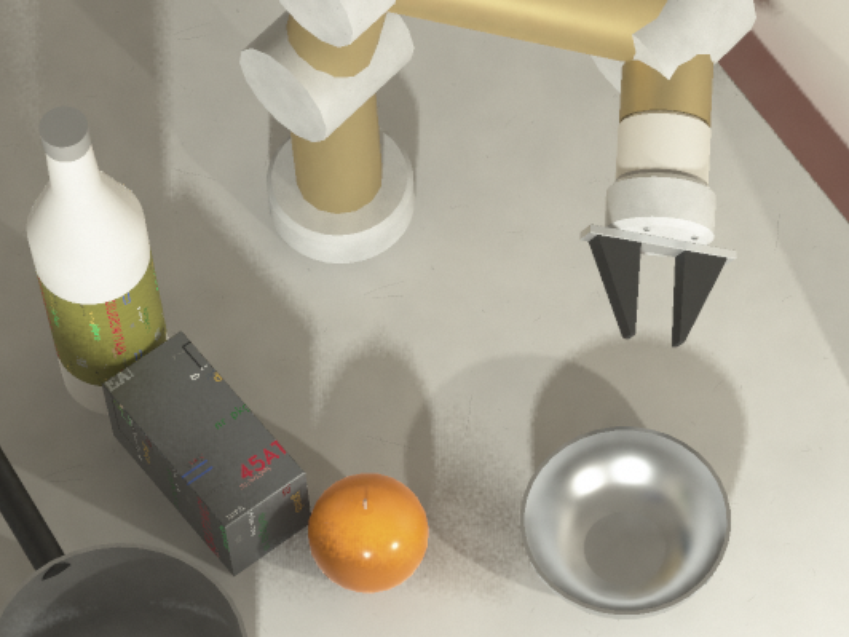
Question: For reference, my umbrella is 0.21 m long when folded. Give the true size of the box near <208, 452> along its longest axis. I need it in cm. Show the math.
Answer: Depth: about 246.6 cm
Edges: (132, 364), (283, 540)
Apparent size = sqrt((283 - 132)^2 + (540 - 364)^2) = 232 px
Focal length: about 3700 px
True size = depth * apparent size / focal length = 246.6 * 232 / 3700 = 15.5 cm
